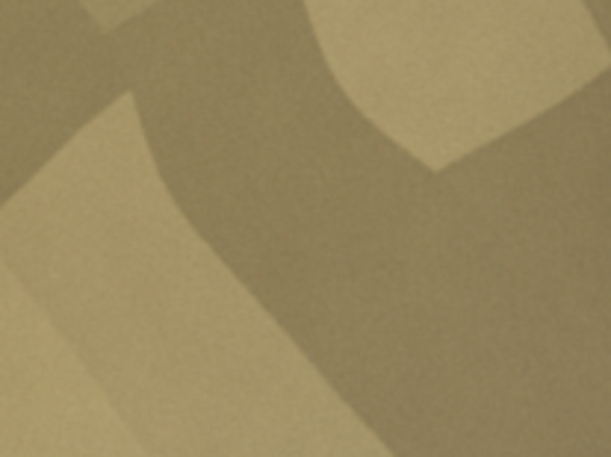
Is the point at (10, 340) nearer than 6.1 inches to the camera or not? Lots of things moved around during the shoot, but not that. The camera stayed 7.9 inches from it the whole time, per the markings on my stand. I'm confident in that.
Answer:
nope
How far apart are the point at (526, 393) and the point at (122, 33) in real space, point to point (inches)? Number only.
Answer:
3.4
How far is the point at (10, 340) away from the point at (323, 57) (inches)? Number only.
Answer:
2.6
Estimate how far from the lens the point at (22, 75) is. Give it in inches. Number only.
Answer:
7.7
